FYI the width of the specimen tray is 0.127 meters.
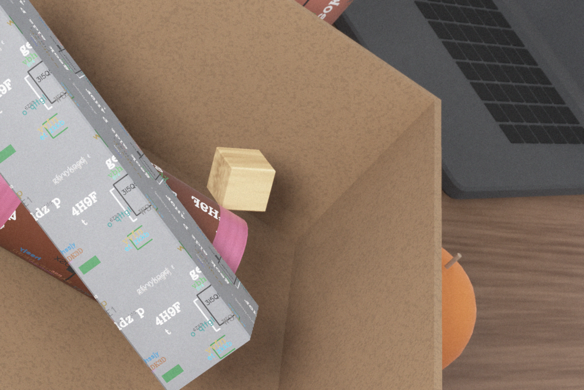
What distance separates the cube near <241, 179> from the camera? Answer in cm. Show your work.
True size ~ 3.0 cm
Edge pixels: (210, 171), (271, 186)
Apparent size = sqrt((271 - 210)**2 + (186 - 171)**2) = 63 px
Focal length ~ 1510 px
Depth = focal length * true size / apparent size = 1510 * 3.0 / 63 = 71.9 cm
